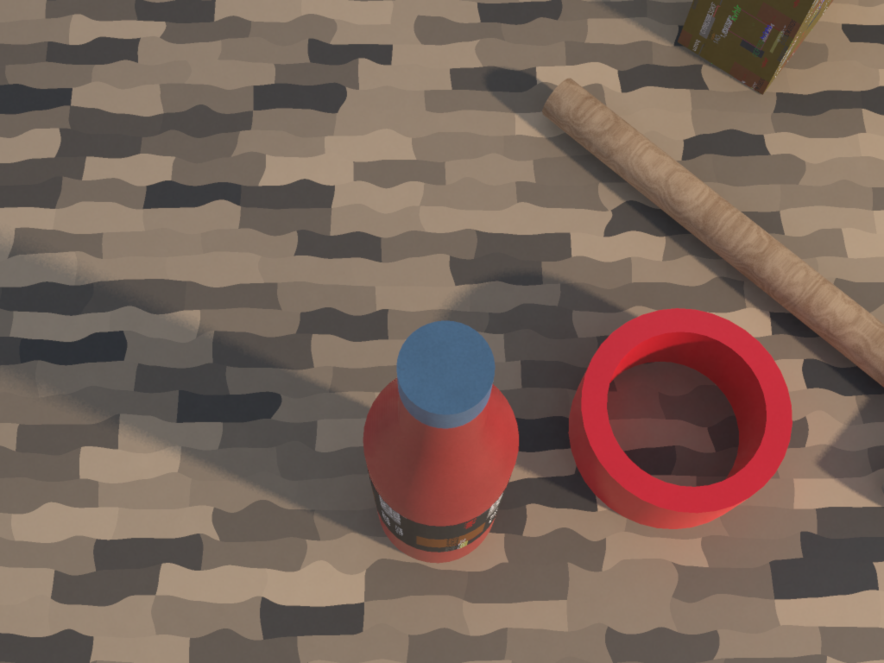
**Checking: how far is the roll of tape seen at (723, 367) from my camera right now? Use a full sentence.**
The roll of tape seen at (723, 367) is at a depth of 55.2 centimeters.

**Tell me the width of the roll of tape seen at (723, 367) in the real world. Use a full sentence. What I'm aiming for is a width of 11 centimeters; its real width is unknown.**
The roll of tape seen at (723, 367) measures 10.9 centimeters across.

